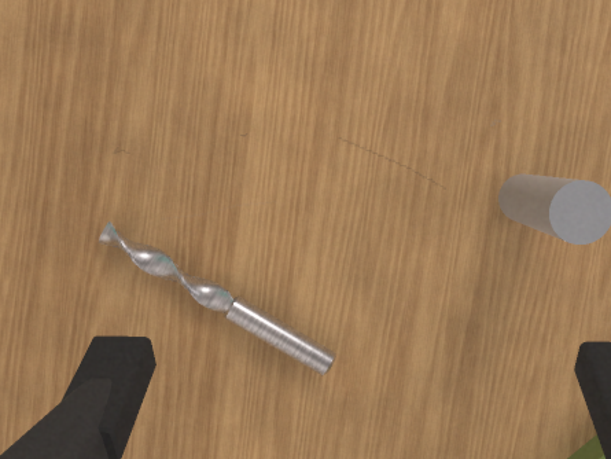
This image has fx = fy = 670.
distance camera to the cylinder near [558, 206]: 21.1 centimetres
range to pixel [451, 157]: 28.7 centimetres
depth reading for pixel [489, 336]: 29.4 centimetres
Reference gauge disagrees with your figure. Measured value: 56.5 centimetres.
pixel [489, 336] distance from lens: 56.5 centimetres
